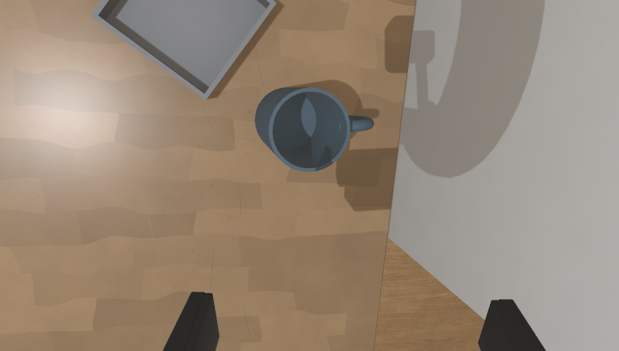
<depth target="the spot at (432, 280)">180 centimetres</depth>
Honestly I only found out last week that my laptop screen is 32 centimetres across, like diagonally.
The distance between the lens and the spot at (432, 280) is 180 centimetres.
